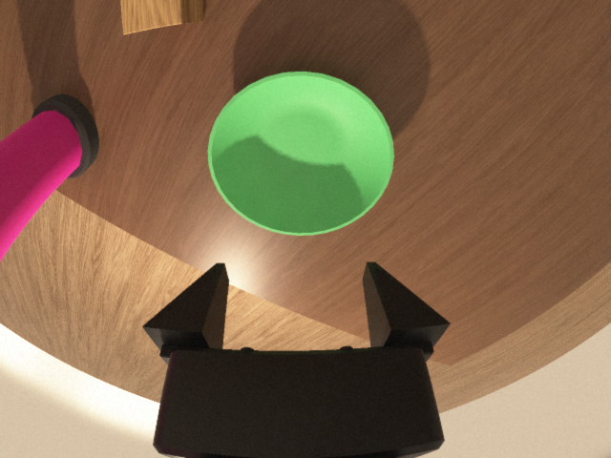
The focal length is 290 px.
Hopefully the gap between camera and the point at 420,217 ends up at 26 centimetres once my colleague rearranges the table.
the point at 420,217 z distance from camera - 29.6 centimetres
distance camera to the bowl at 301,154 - 24.6 centimetres
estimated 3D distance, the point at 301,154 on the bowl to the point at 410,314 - 17.8 centimetres
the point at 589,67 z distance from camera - 16.1 centimetres
